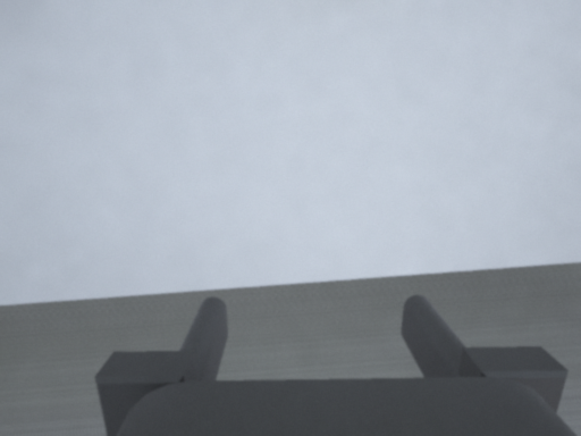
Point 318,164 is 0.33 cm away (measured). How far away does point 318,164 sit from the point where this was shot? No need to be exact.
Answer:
That 0.33 cm doesn't fit this picture. I'd estimate 0.33 m.
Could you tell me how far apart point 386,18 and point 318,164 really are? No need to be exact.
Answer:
0.14 m
